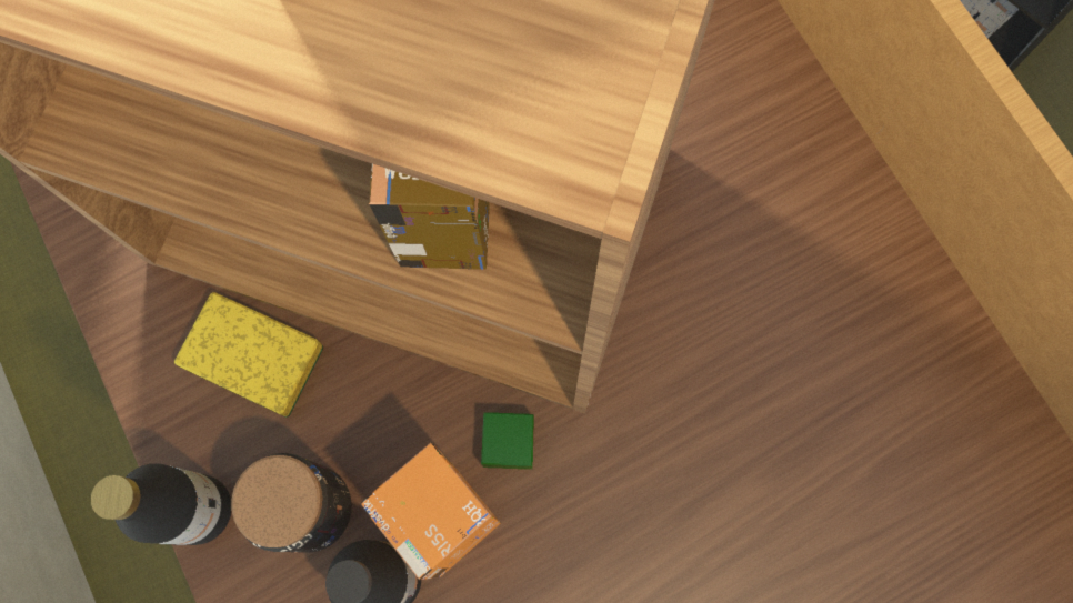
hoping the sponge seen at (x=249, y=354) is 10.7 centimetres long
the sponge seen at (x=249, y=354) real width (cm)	7.2
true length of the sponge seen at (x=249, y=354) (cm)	11.6
